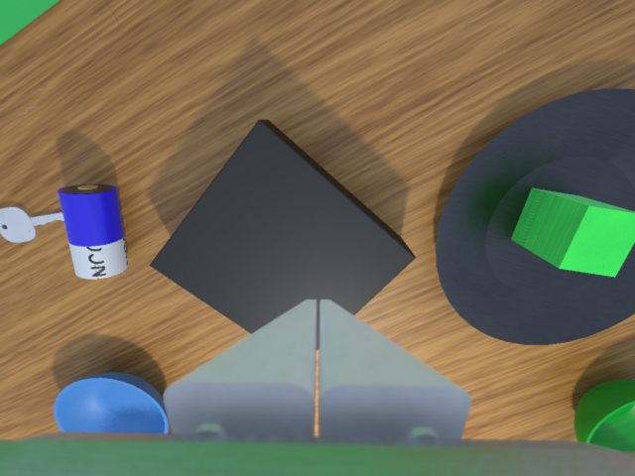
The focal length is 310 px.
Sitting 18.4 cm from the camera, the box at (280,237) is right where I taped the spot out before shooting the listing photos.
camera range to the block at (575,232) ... 17 cm
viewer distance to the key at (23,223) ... 21.5 cm
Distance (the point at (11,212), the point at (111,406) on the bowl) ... 17.8 cm
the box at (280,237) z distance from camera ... 18.4 cm
